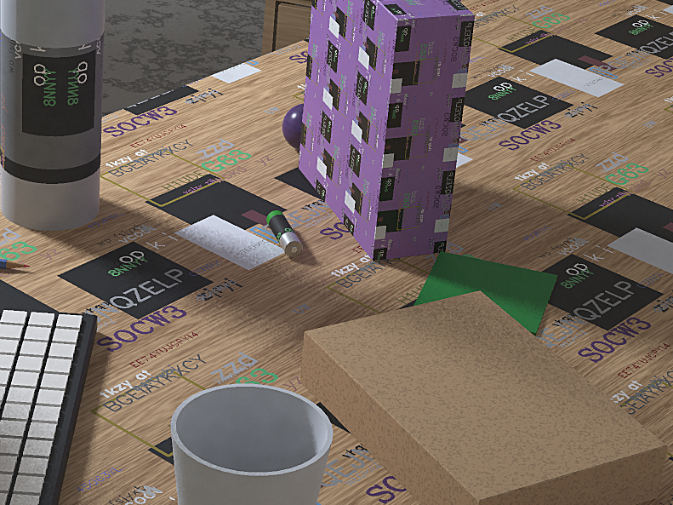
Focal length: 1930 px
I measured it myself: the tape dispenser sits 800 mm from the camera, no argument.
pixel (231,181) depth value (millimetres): 1561
